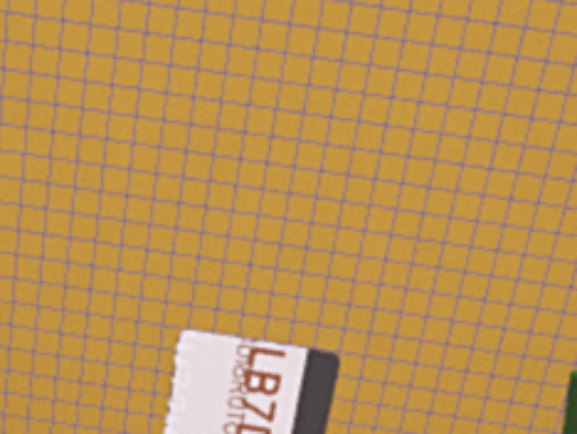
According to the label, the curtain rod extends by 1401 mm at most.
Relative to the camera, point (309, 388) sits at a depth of 270 mm.
